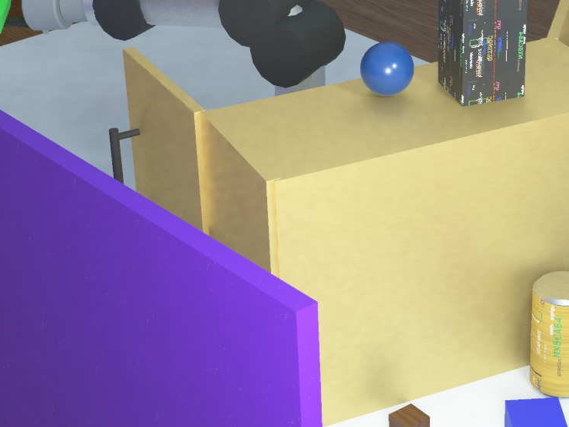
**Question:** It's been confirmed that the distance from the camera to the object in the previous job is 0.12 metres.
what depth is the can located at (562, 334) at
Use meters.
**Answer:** I'd say 1.58 metres.

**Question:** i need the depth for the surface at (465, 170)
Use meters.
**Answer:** The depth is 1.53 metres.

